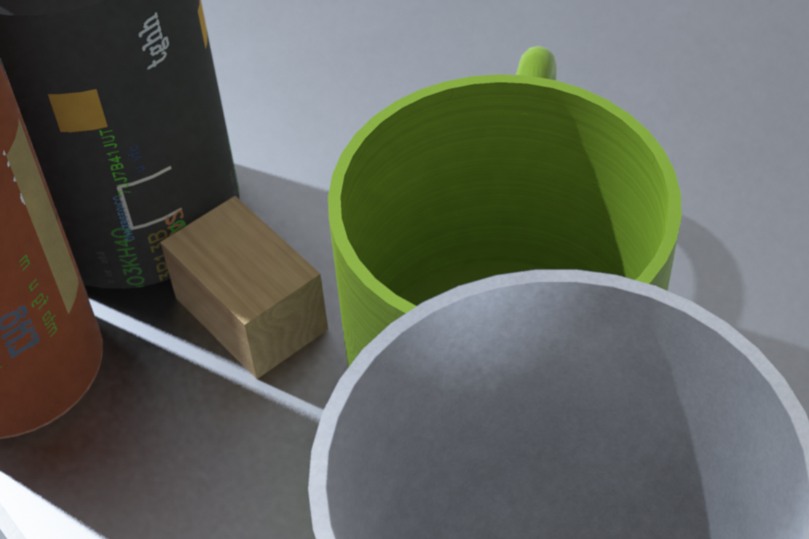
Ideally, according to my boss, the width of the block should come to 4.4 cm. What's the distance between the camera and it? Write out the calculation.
Physical size ≈ 4.8 cm
Opposite edges: (188, 225), (305, 344)
Size in pixels = sqrt((305 - 188)^2 + (344 - 225)^2) = 167 px
Focal length ≈ 1330 px
Depth = focal length * physical size / size in pixels = 1330 * 4.8 / 167 = 38.2 cm
